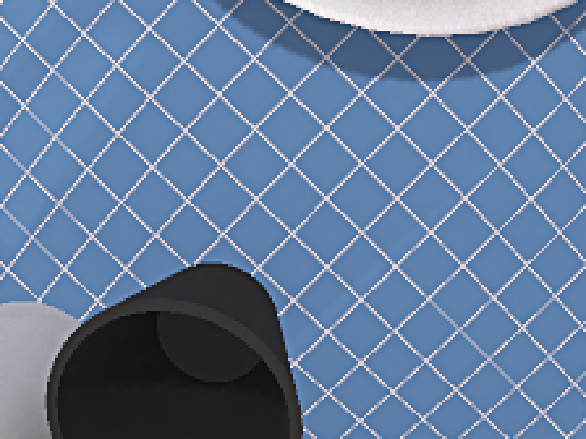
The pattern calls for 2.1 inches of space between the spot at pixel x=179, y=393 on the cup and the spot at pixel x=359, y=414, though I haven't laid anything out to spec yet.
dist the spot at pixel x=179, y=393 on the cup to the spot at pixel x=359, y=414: 2.7 inches
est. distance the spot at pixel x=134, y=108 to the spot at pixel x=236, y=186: 1.8 inches
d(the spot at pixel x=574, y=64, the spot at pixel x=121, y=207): 6.5 inches
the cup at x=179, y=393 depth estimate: 8.6 inches
